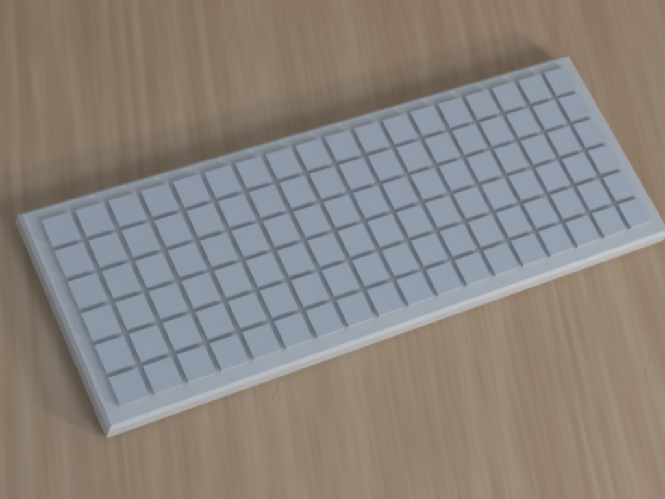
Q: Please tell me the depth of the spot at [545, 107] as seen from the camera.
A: 960 millimeters
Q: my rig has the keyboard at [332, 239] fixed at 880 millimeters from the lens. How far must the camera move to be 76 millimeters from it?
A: 804 millimeters
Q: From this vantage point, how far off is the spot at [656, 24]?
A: 1029 millimeters
